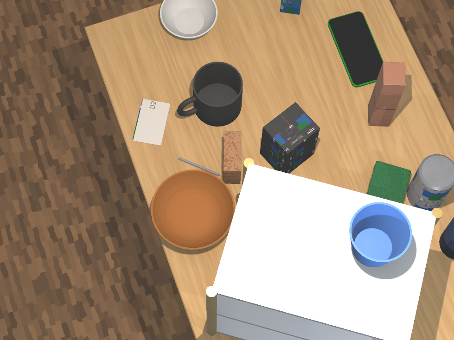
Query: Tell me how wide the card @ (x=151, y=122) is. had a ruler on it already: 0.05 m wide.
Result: 0.05 m
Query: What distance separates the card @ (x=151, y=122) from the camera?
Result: 1.76 m
